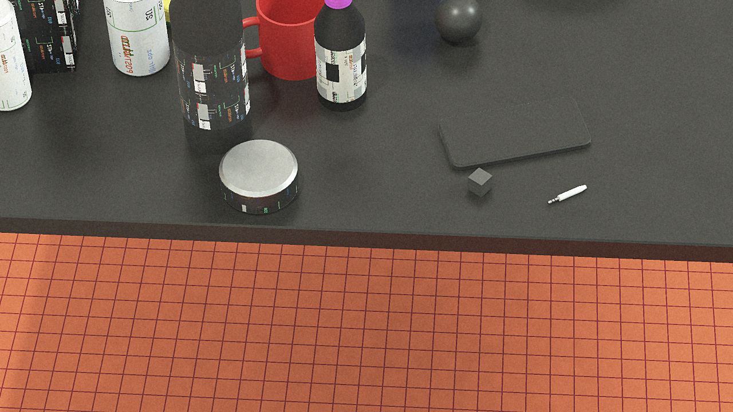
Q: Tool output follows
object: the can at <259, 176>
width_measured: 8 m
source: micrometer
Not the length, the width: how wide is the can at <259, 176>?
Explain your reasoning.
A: 8 m can't be right, so I'll go by the picture.
Distance: about 201.9 cm
Edge pixels: (220, 180), (297, 173)
Size in the image = sqrt((297 - 220)^2 + (180 - 173)^2) = 77 px
Focal length: about 1880 px
Real size = distance * size in the image / focal length = 201.9 * 77 / 1880 = 8.3 cm
